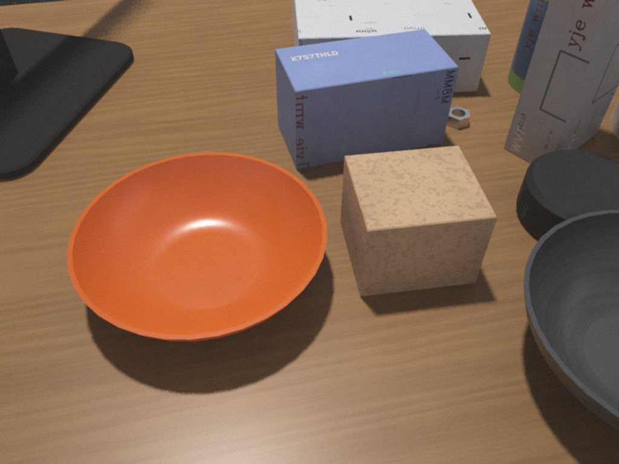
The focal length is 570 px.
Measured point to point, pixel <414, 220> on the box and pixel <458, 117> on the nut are 20.5 centimetres apart.
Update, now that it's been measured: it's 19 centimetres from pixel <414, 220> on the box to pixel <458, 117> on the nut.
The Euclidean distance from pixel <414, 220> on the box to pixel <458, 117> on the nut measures 19 centimetres.
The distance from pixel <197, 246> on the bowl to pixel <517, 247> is 21.5 centimetres.
